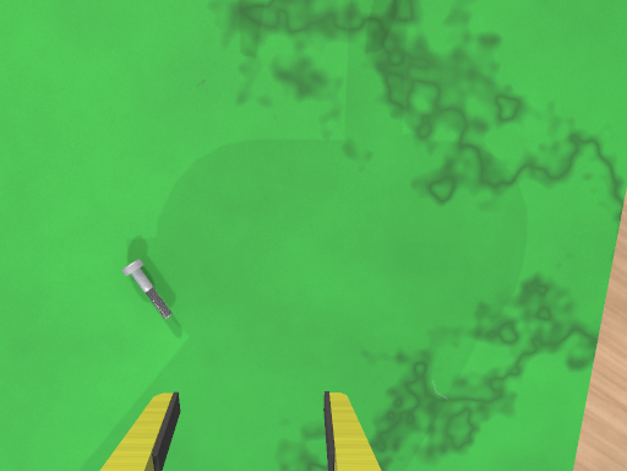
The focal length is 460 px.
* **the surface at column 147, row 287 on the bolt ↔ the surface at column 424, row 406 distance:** 126 millimetres
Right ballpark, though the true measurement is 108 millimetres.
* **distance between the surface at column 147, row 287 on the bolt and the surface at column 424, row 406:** 108 millimetres
